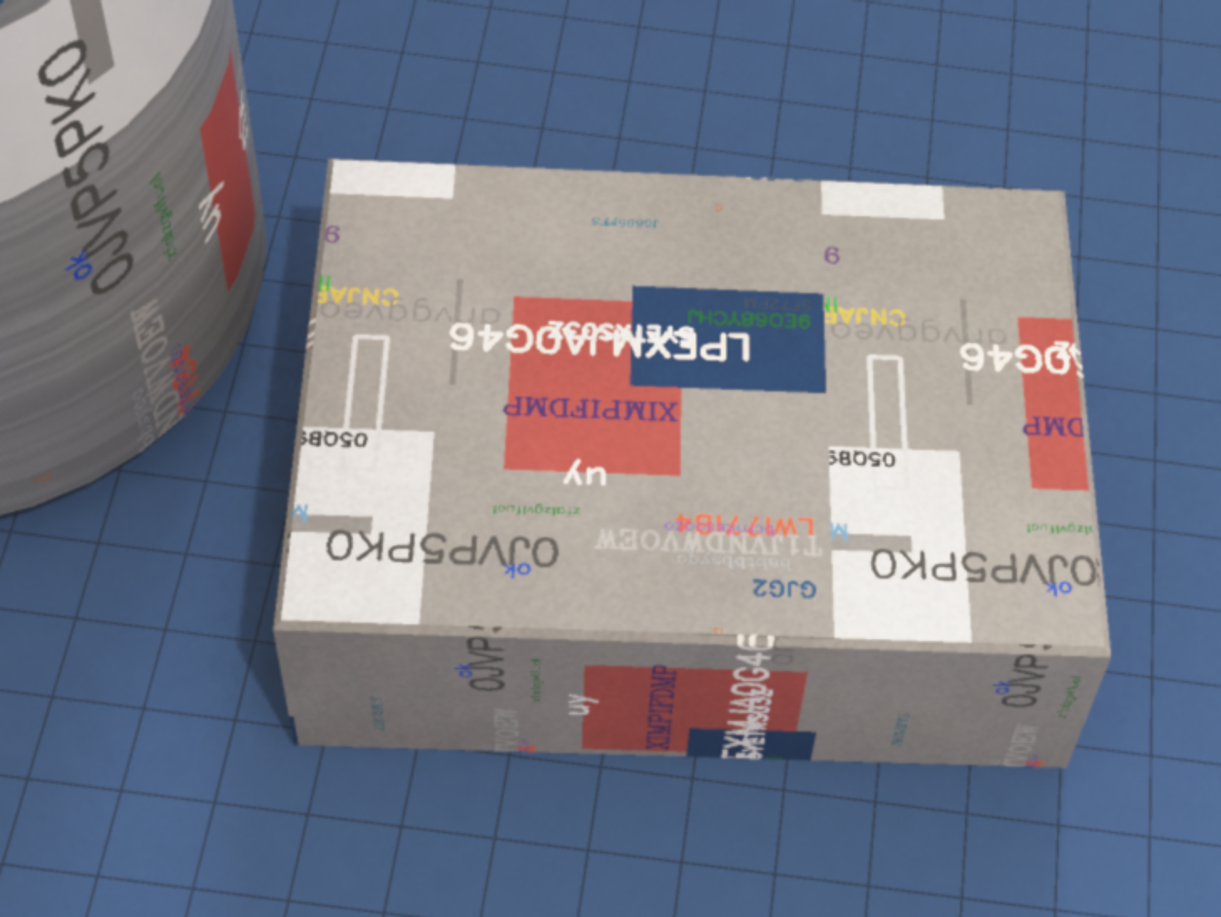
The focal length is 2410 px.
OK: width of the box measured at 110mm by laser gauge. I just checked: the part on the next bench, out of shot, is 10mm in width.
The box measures 110mm across.
